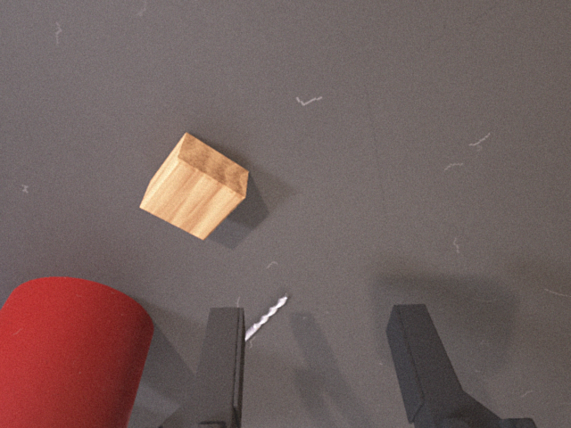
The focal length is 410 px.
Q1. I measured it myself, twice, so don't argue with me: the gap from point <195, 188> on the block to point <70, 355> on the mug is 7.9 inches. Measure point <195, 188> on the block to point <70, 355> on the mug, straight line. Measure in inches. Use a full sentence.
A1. The Euclidean distance from point <195, 188> on the block to point <70, 355> on the mug measures 7.9 inches.

